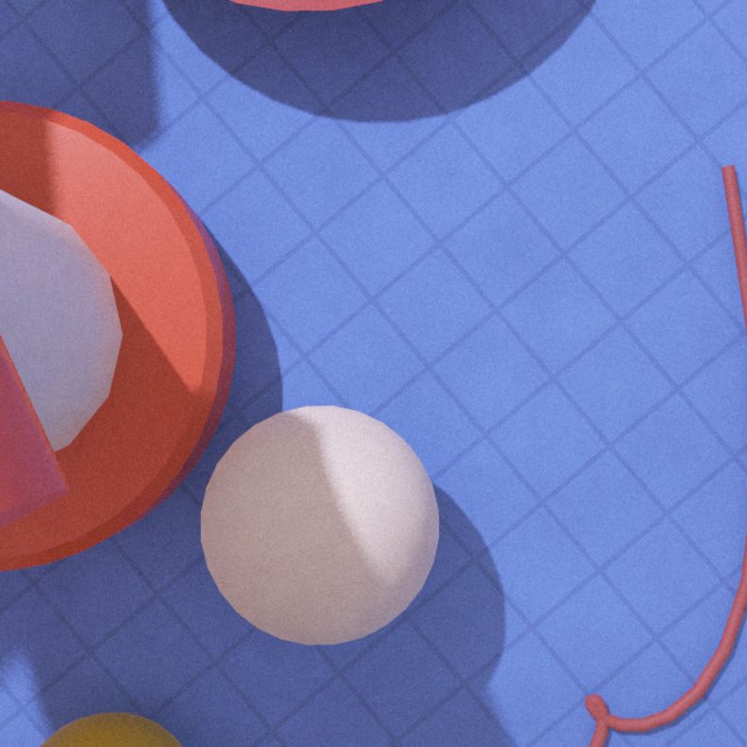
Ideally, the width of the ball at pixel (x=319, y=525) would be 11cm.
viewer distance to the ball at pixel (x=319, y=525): 28.4cm
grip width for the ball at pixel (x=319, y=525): 6.3cm
